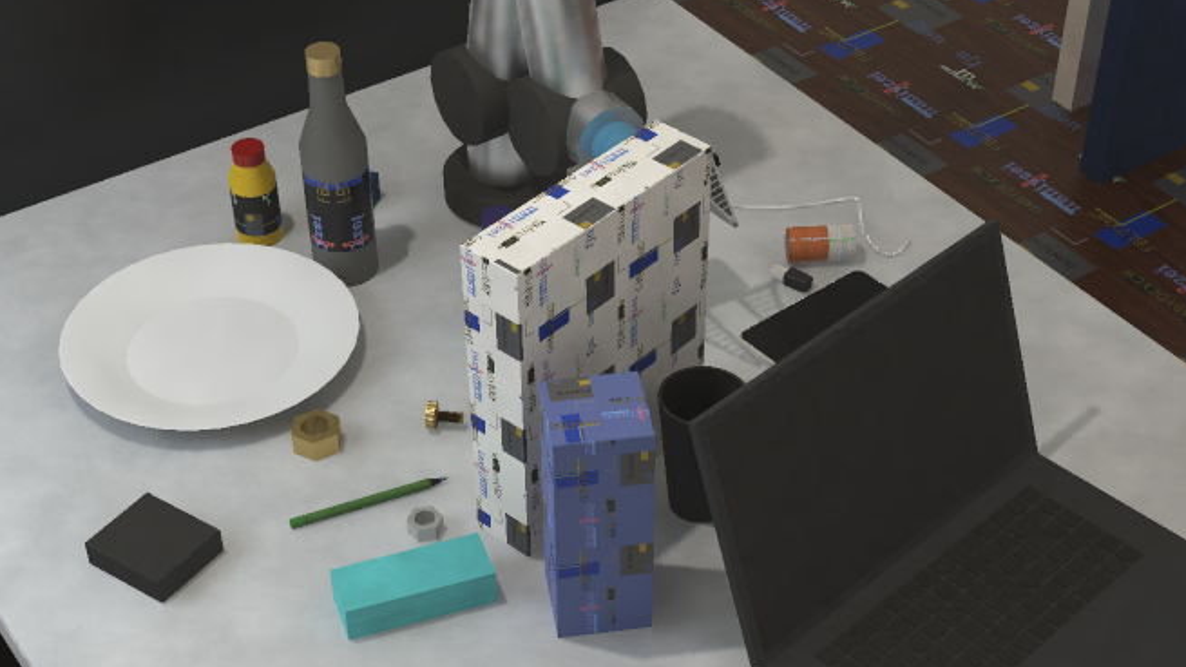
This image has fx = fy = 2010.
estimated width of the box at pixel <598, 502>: 8 cm
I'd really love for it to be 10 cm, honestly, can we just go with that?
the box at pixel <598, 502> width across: 8 cm
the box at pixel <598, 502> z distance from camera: 143 cm
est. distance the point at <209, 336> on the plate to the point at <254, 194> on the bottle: 15 cm
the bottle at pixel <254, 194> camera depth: 185 cm
